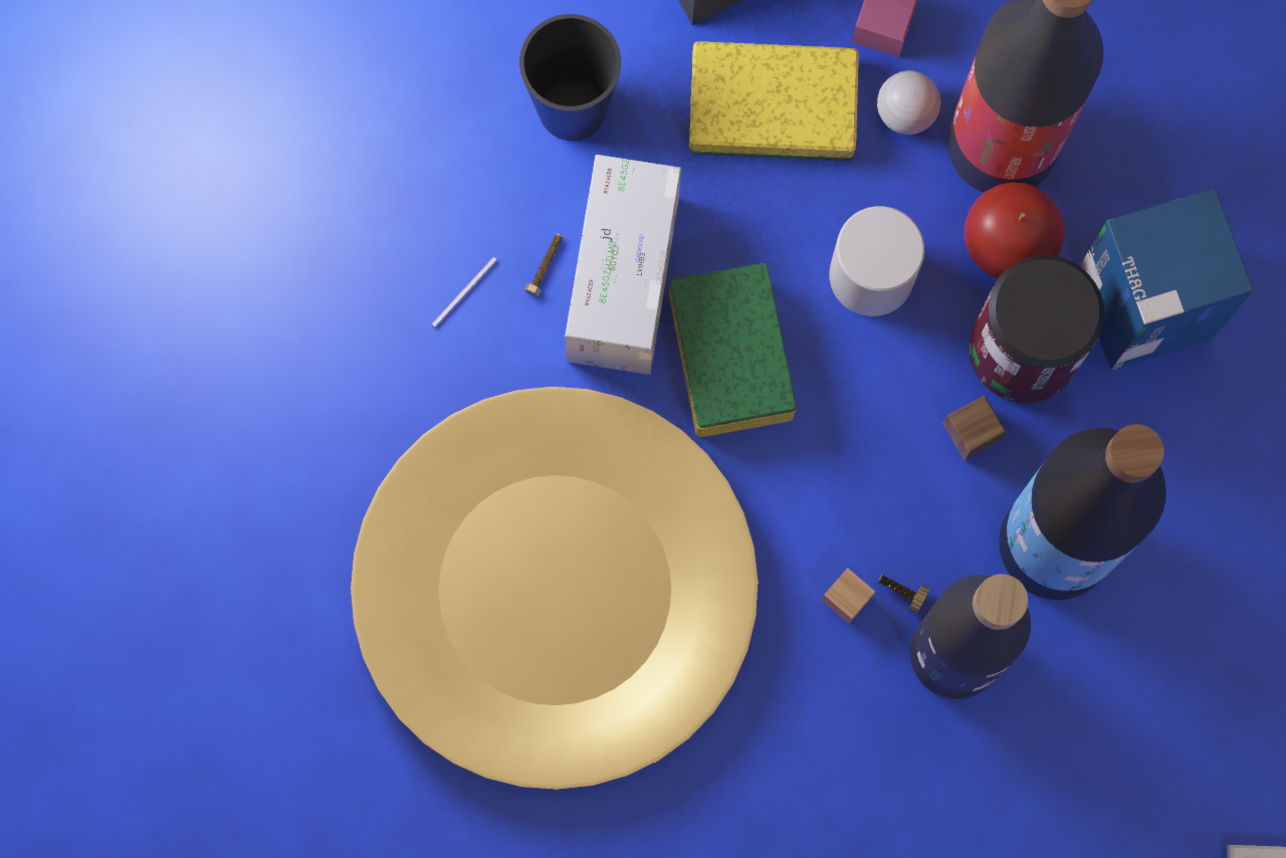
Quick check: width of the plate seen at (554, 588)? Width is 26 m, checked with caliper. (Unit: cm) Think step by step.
26 m can't be right, so I'll go by the picture.
Distance from the camera ~ 187.0 cm
Opposite edges: (412, 730), (697, 445)
Apparent span = sqrt((697 - 412)**2 + (730 - 445)**2) = 403 px
Focal length ~ 2870 px
Actual span = distance from the camera * apparent span / focal length = 187.0 * 403 / 2870 = 26.3 cm
